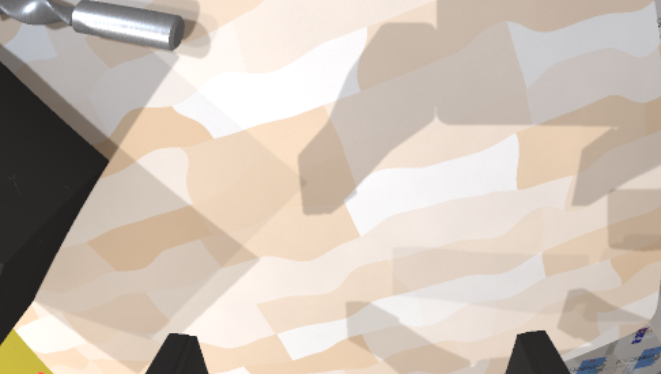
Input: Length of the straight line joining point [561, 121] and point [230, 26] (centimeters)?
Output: roughly 11.9 cm
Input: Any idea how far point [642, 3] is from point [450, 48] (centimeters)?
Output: roughly 7.7 cm
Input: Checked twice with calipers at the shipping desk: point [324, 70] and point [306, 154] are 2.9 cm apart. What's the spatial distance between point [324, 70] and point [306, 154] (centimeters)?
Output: 2.9 cm
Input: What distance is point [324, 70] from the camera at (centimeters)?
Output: roughly 13.1 cm
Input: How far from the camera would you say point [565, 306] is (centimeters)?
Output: roughly 17.3 cm
